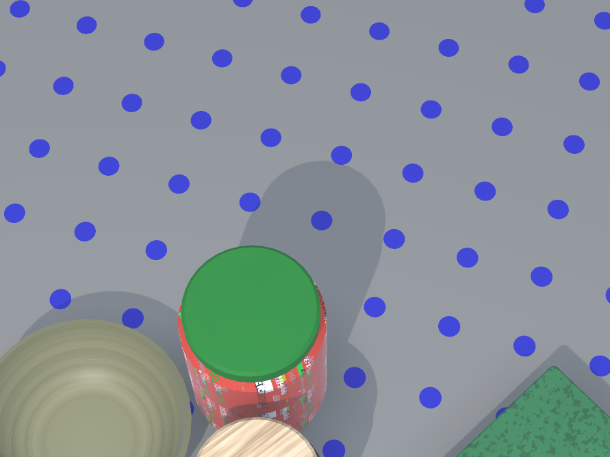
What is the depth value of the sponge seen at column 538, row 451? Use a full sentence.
Relative to the camera, the sponge seen at column 538, row 451 sits at a depth of 97.9cm.

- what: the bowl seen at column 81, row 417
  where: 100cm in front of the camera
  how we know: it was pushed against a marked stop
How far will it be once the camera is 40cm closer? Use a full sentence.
Going by the figure you gave, it's 60cm.

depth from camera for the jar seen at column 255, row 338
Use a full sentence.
The camera sees the jar seen at column 255, row 338 at a depth of 88.3cm.

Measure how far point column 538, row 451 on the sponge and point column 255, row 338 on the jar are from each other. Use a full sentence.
Point column 538, row 451 on the sponge and point column 255, row 338 on the jar are 19.6cm apart.

